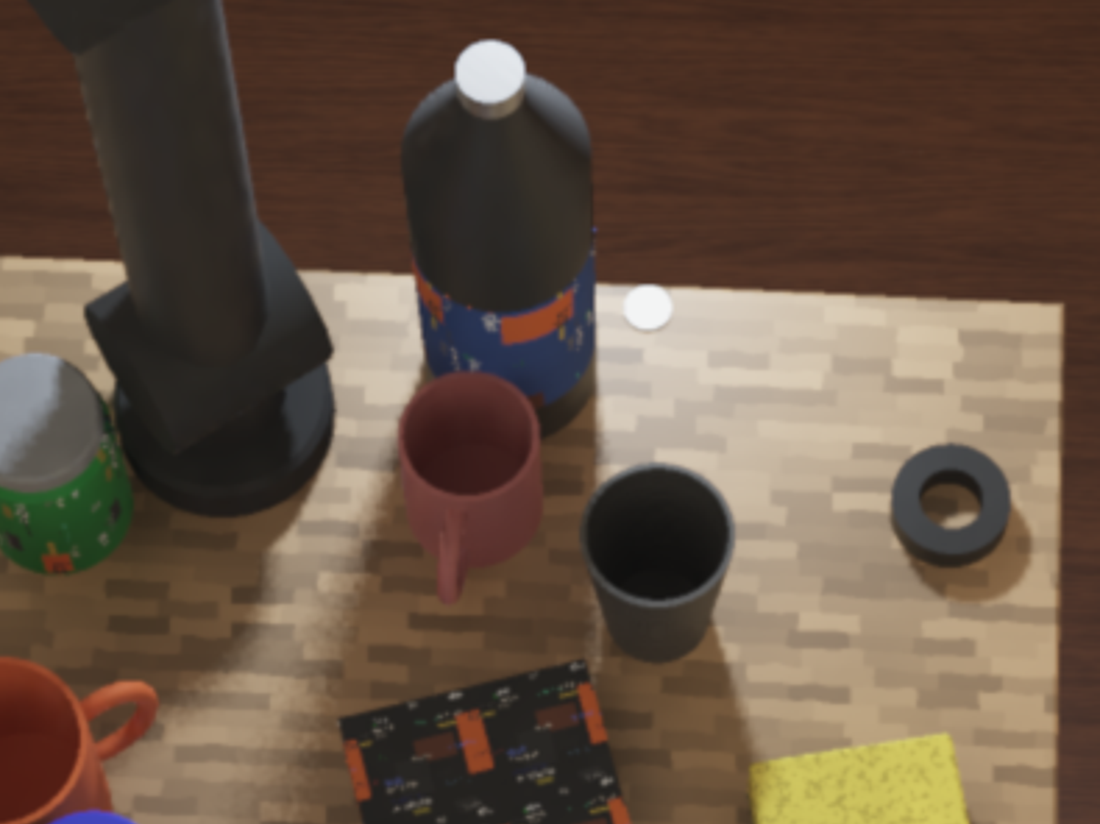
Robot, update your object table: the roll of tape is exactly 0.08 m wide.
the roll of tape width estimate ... 0.08 m
